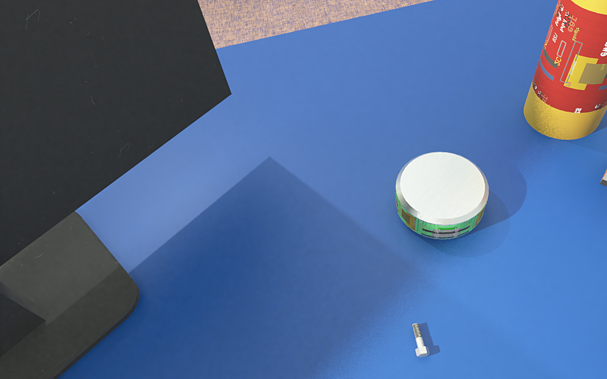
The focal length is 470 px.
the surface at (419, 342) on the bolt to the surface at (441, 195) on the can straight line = 13.4 cm.
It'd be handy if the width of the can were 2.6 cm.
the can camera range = 44 cm.
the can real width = 8.2 cm.
